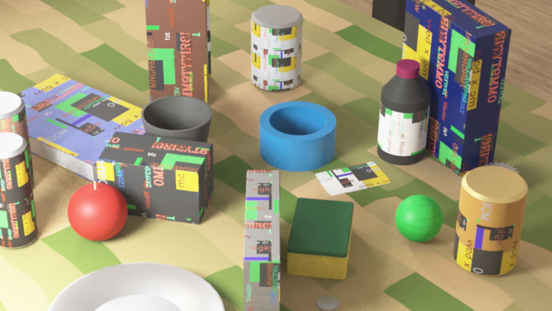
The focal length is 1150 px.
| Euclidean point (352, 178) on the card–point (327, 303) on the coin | 26 cm |
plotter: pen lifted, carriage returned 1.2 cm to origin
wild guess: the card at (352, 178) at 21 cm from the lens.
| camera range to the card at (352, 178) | 149 cm |
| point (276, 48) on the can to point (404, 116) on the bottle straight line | 25 cm |
